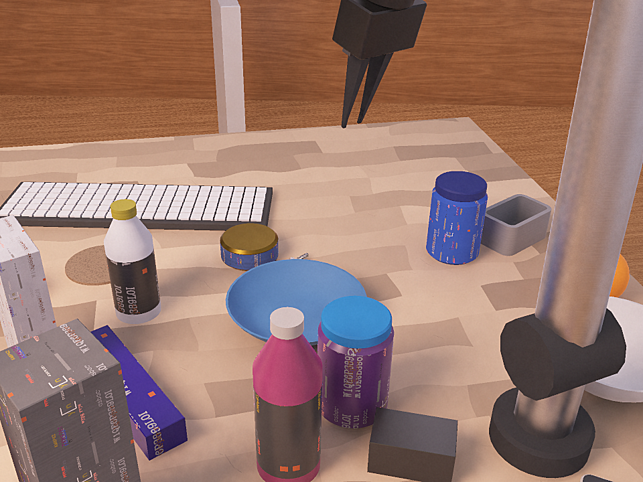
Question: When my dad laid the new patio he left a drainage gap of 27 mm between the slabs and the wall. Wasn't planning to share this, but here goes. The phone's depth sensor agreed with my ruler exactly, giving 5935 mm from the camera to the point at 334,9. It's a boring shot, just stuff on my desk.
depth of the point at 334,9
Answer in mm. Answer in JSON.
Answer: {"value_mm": 5935}

